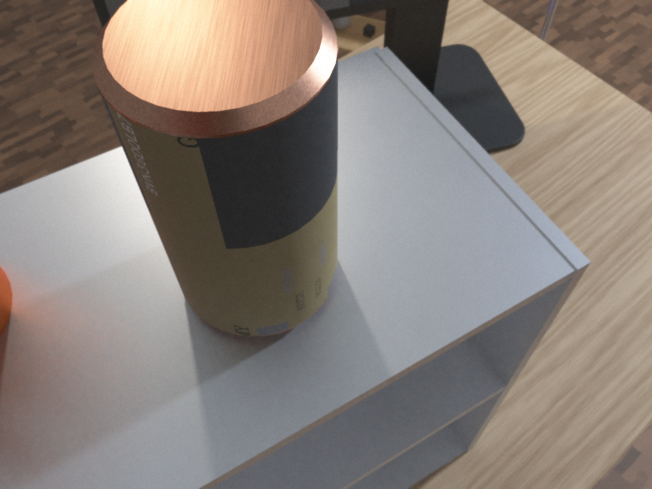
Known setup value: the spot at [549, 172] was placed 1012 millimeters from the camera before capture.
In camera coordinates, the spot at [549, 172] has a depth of 1012 millimeters.
